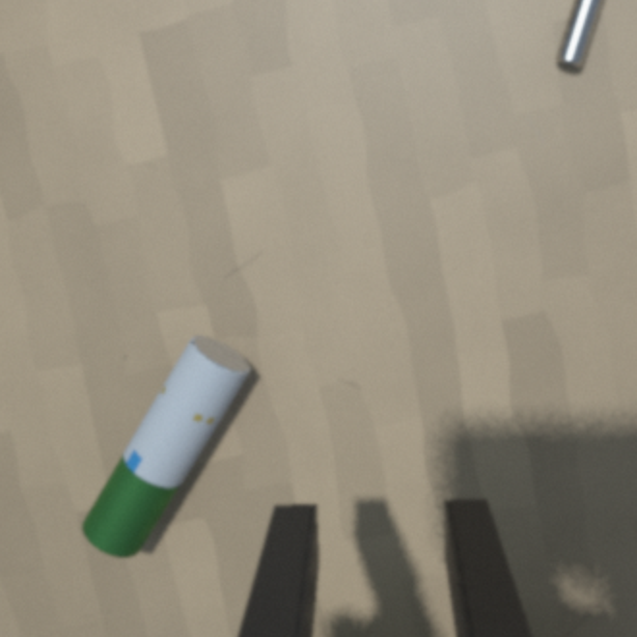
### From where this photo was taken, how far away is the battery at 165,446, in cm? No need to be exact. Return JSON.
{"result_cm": 18}

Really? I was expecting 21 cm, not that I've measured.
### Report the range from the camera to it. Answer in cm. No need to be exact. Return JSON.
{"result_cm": 18}

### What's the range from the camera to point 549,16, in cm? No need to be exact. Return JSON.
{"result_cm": 17}

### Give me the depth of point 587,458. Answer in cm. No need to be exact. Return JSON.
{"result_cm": 18}

